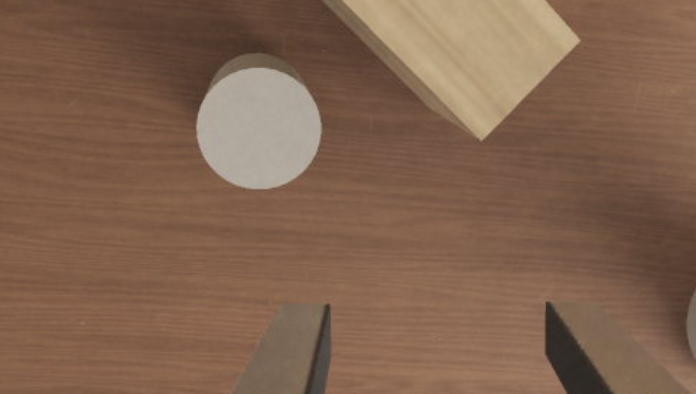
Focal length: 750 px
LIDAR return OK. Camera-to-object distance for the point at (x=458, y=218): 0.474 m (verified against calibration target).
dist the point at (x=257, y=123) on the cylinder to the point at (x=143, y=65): 0.111 m
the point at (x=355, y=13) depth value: 0.33 m
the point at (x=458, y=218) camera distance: 0.474 m
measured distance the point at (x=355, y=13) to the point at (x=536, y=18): 0.084 m
